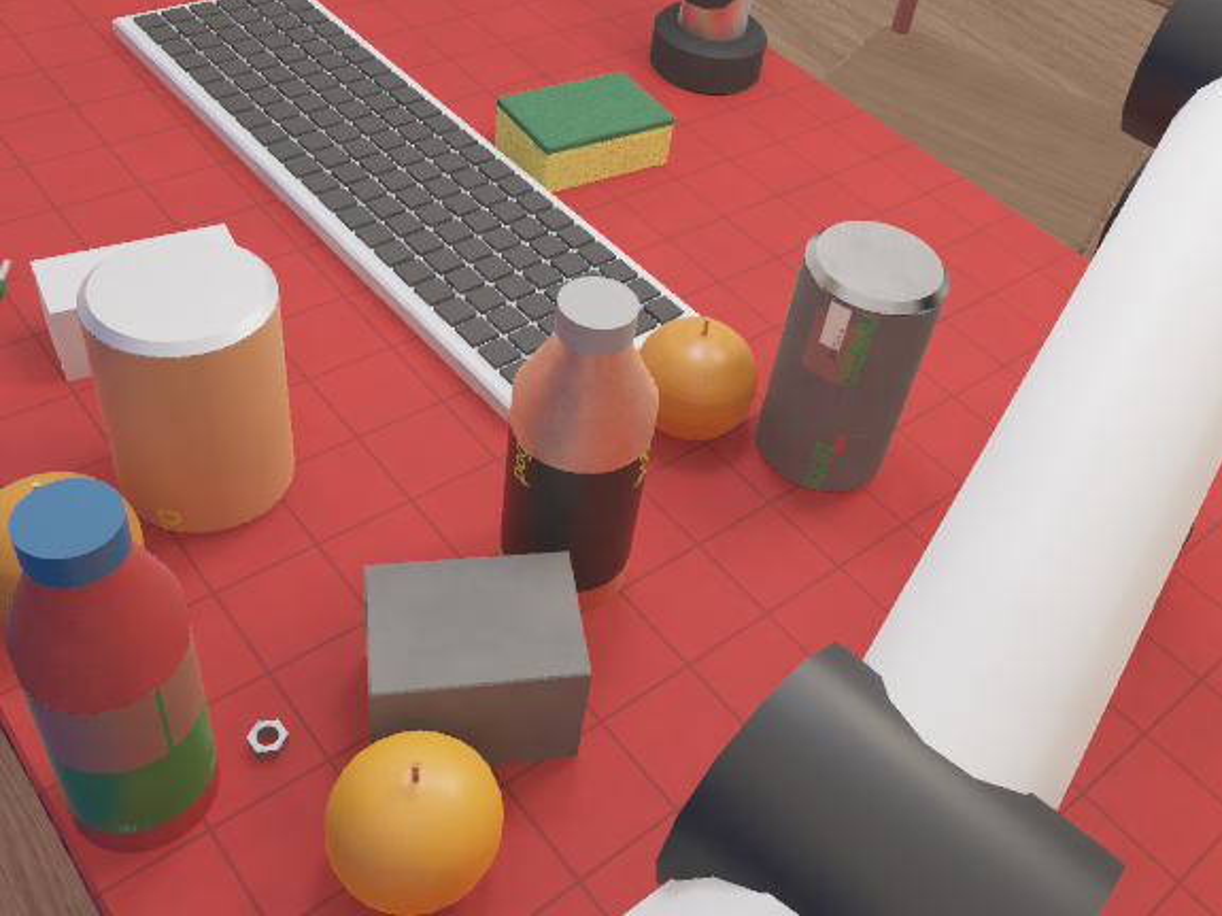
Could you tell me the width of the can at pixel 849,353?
Roughly 2.5in.
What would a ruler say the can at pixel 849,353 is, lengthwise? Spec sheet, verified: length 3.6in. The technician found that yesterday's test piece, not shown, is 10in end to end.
3.6in.
